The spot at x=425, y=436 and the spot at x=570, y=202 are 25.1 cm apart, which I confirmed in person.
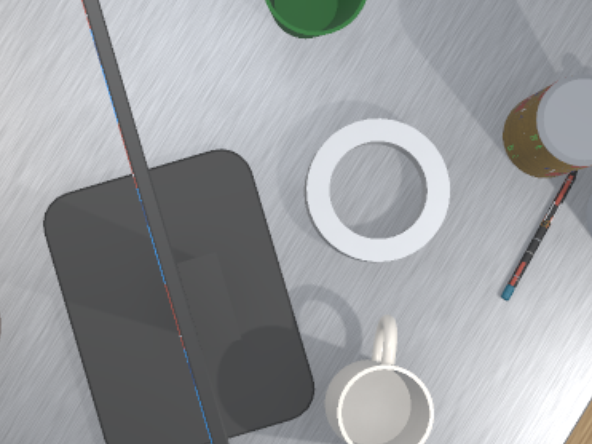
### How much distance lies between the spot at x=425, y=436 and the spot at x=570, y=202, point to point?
25.1 cm

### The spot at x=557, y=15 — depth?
approximately 131.9 cm

